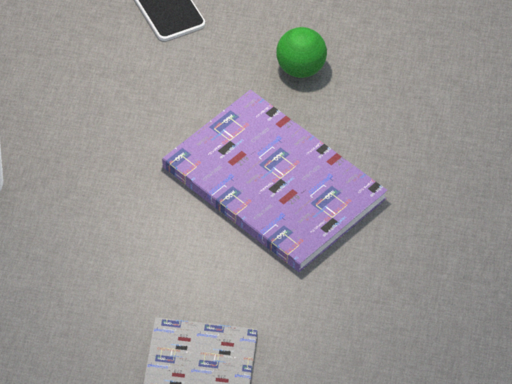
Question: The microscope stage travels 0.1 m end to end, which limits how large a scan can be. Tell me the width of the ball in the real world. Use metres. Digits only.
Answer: 0.06

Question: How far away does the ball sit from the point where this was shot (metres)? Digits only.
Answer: 3.07

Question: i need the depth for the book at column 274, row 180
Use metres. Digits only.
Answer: 2.99

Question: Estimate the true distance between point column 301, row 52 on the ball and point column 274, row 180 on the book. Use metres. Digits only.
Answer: 0.19

